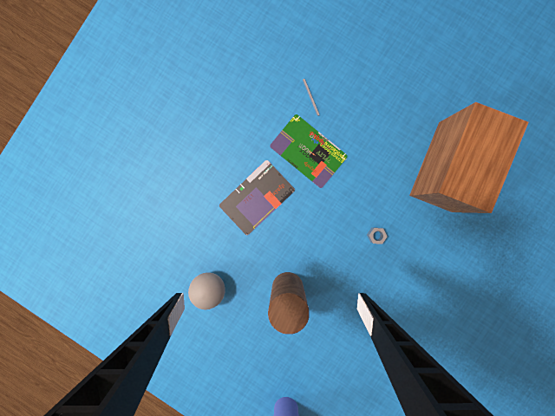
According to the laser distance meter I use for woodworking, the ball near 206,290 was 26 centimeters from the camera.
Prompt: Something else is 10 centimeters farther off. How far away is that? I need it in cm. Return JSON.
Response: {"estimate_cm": 36}

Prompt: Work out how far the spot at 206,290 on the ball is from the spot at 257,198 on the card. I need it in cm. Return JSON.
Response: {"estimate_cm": 10.7}

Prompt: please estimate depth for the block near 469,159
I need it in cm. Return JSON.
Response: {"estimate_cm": 23.3}

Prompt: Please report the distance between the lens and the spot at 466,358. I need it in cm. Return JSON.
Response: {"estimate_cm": 28.8}

